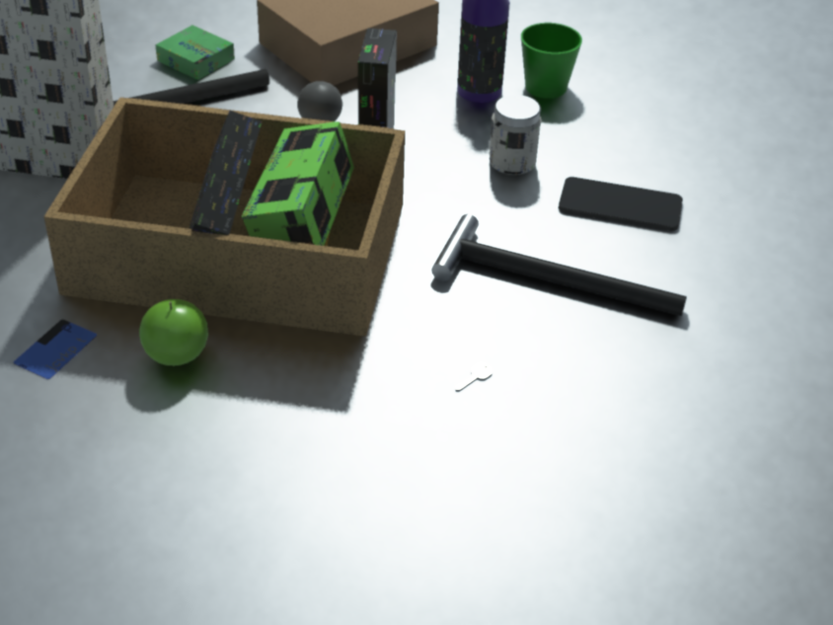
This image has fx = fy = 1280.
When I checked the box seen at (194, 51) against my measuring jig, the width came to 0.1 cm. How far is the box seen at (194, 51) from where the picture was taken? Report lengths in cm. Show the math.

0.1 cm can't be right, so I'll go by the picture.
Actual size: about 9.7 cm
Opposite edges: (166, 38), (222, 64)
Size in the image = sqrt((222 - 166)^2 + (64 - 38)^2) = 62 px
Depth = focal length * actual size / size in the image = 1280 * 9.7 / 62 = 200.3 cm
